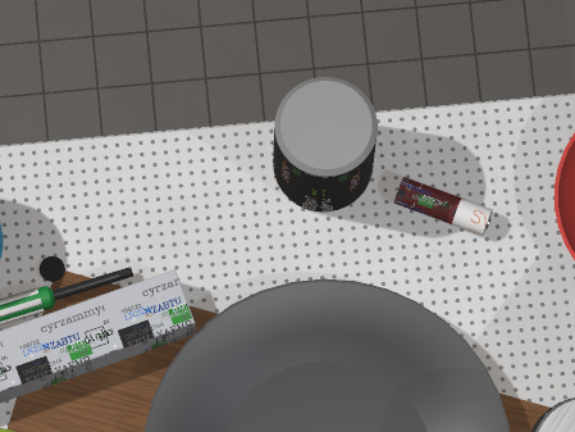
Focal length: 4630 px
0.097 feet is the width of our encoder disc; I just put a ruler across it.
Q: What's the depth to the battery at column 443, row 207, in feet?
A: 11.2 feet
